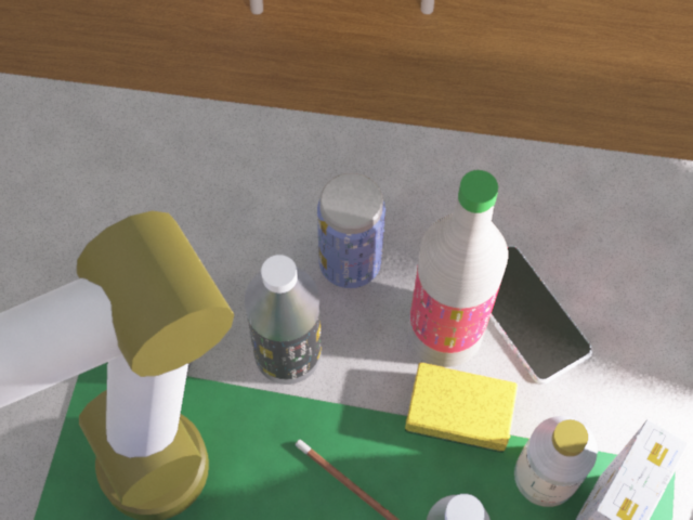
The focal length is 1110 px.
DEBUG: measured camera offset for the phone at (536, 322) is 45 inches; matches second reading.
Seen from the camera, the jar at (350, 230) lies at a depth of 41 inches.
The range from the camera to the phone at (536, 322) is 45 inches.
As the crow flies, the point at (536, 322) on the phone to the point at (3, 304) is 22 inches.
